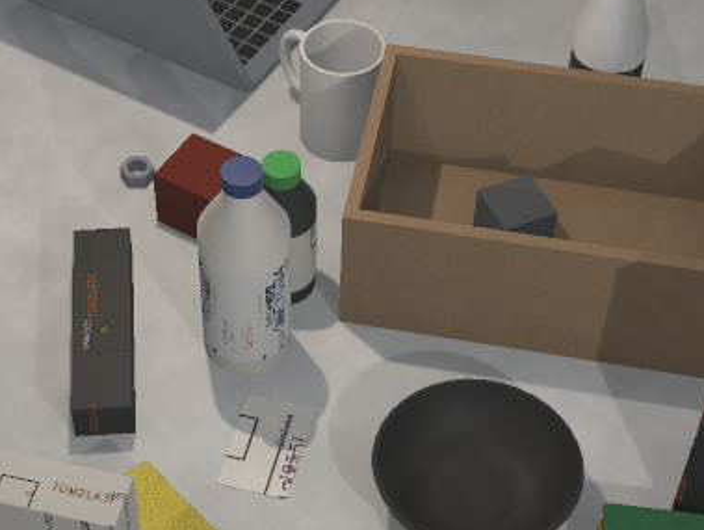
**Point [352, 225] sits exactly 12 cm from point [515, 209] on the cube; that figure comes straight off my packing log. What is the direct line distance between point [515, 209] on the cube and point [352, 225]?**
It's 12 cm, as stated.

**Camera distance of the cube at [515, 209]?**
The camera is 93.9 cm from the cube at [515, 209].

